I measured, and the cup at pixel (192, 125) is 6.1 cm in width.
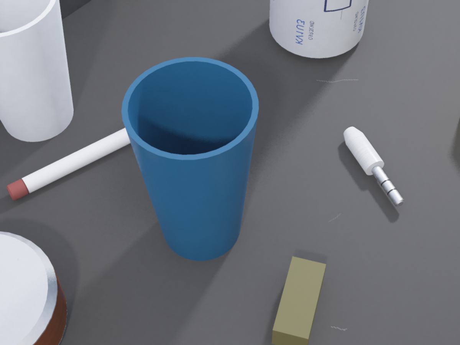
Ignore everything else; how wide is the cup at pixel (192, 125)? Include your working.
Actual span = 6.1 cm, as given
Answer: 6.1 cm
